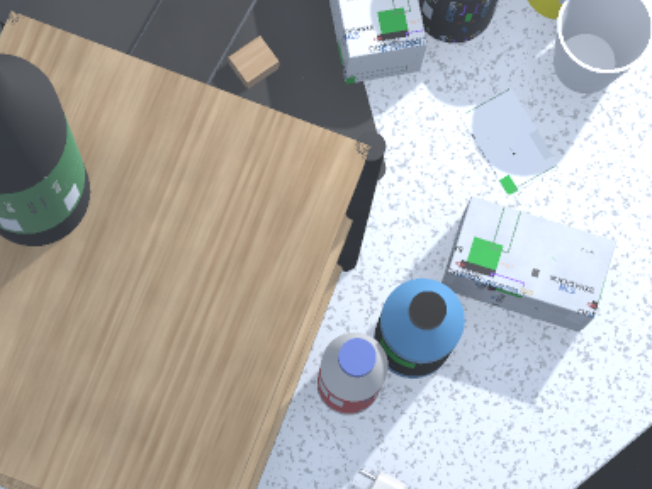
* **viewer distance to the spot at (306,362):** 1.6 meters.
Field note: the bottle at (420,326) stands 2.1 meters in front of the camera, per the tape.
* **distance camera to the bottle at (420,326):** 2.1 meters.
